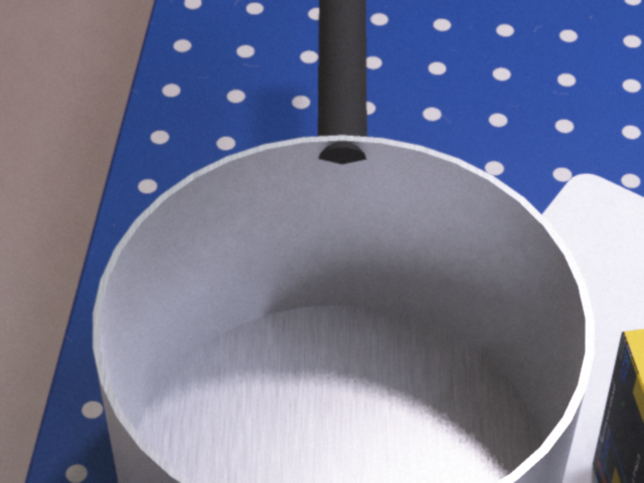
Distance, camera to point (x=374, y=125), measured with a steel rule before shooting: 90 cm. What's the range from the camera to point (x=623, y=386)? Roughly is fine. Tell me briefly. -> Point (x=623, y=386) is at a depth of 70 cm.
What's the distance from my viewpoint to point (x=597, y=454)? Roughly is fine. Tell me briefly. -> The camera is separated from point (x=597, y=454) by 76 cm.
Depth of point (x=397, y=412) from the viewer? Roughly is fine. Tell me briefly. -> The depth of point (x=397, y=412) is 78 cm.
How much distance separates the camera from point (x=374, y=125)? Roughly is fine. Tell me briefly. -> Point (x=374, y=125) sits 90 cm from the camera.
